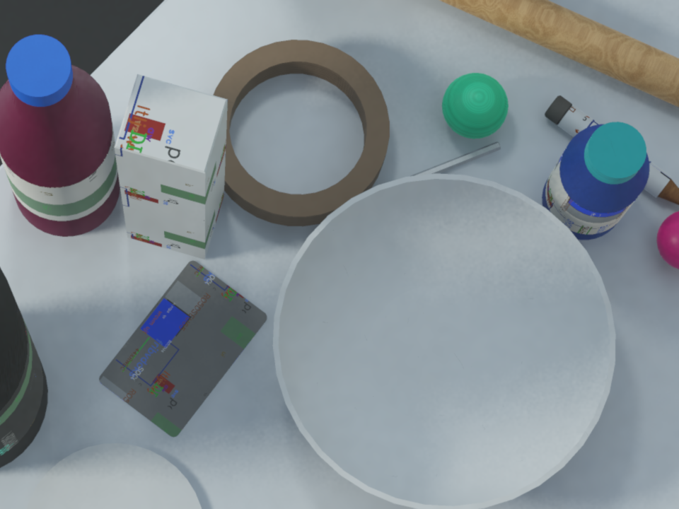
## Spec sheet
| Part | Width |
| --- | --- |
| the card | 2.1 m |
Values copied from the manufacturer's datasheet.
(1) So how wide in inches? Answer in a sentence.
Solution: 2.1 m can't be right. It looks like about 2.1 inches.
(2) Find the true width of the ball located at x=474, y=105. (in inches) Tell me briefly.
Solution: 1.4 inches
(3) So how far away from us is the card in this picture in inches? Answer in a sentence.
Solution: The camera is 50.7 inches from the card.
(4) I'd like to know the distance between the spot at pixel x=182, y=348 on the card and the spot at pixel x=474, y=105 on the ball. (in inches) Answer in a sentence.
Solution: I get 8.2 inches.
